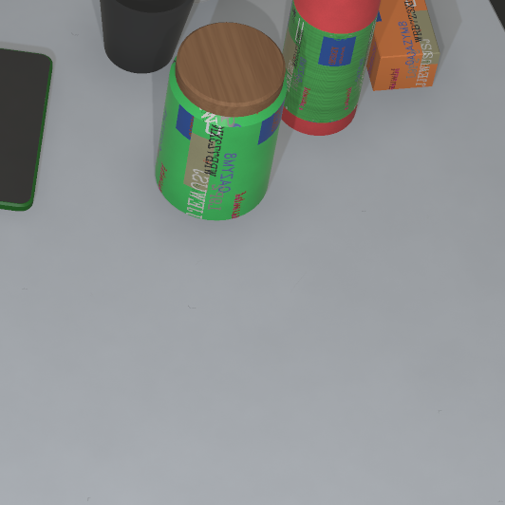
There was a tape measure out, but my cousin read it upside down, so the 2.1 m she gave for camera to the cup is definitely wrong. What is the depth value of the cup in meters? ~2.42 m
